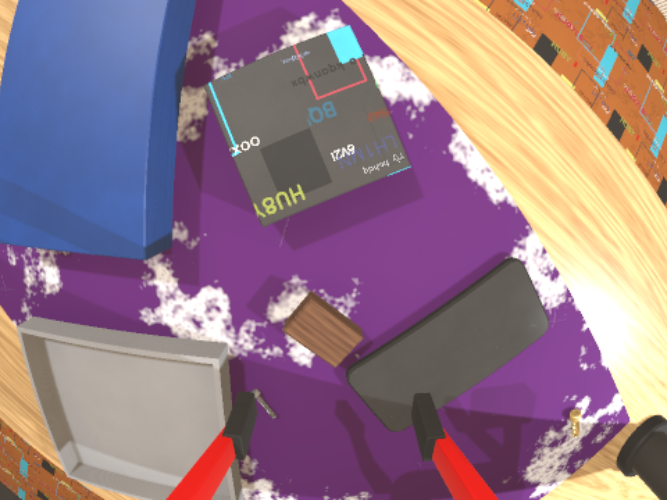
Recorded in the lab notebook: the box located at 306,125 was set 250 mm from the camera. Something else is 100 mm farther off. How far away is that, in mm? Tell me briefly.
Going by the figure you gave, it's 350 mm.
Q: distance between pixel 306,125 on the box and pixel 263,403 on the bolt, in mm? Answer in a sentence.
The 3D distance between pixel 306,125 on the box and pixel 263,403 on the bolt comes to 257 mm.
